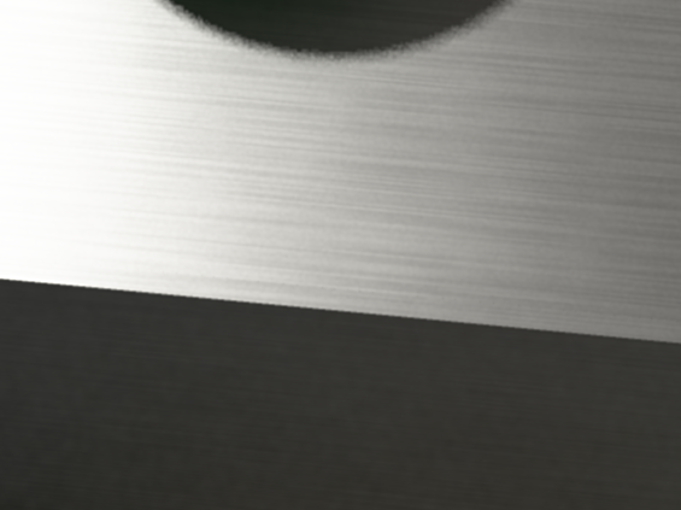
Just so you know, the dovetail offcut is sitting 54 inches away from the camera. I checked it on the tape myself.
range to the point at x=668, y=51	18 inches
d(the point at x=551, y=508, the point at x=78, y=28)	6 inches
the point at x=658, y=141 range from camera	18 inches
